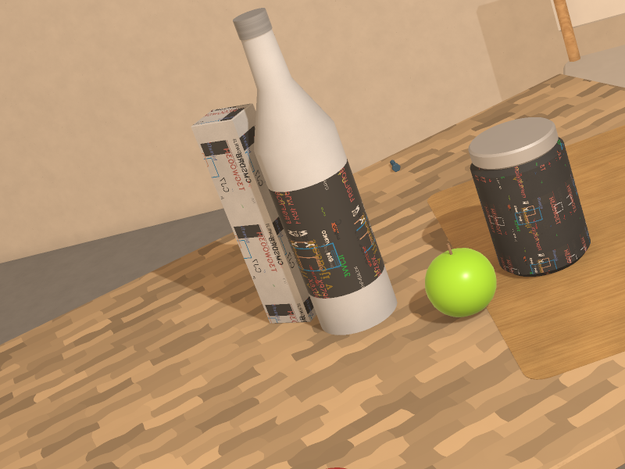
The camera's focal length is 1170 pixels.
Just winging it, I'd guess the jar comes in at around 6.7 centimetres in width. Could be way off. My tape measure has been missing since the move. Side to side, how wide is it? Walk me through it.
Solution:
Distance from the camera ~ 103.9 cm
Endpoints: (482, 210), (575, 184)
Span in the image = sqrt((575 - 482)**2 + (210 - 184)**2) = 97 px
Real span = distance from the camera * span in the image / focal length = 103.9 * 97 / 1170 = 8.6 cm
